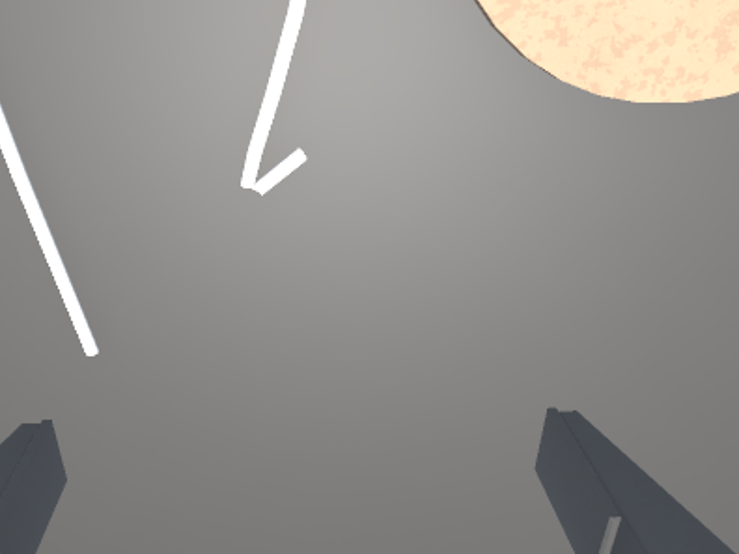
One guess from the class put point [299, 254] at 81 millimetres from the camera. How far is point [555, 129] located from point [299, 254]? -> 65 millimetres
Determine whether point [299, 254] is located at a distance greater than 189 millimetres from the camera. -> No
